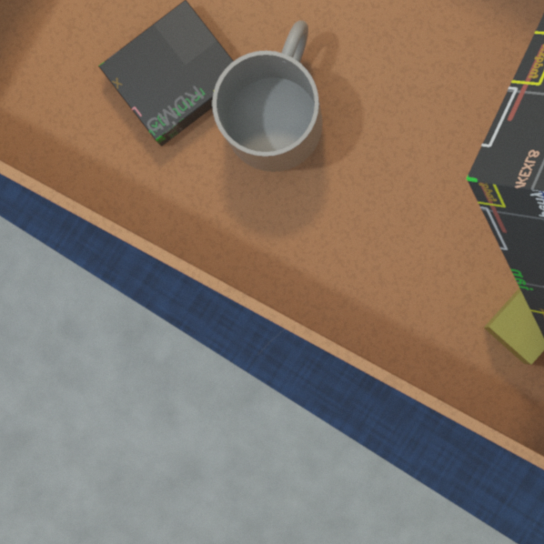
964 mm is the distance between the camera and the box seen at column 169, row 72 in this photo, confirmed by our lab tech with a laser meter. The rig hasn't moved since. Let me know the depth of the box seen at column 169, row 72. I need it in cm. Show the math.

Distance from the camera = 96.4 cm, as given
So the depth is 96.4 cm.
